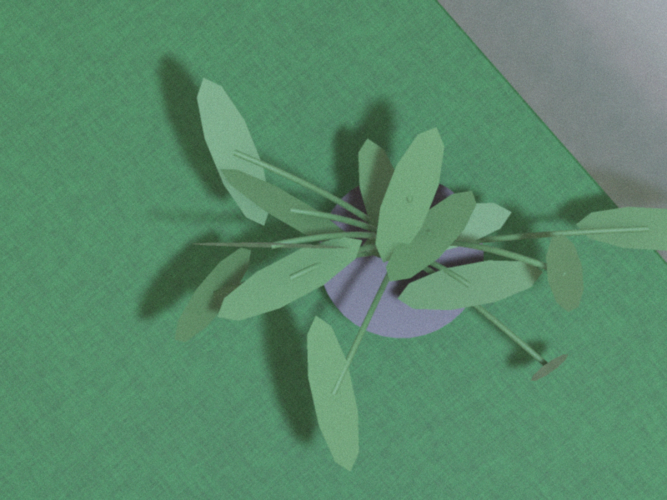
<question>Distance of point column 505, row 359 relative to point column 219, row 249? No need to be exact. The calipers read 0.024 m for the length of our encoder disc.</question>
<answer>0.2 m</answer>
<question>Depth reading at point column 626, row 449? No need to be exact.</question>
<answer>2 m</answer>
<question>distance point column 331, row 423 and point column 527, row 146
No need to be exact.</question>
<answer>0.5 m</answer>
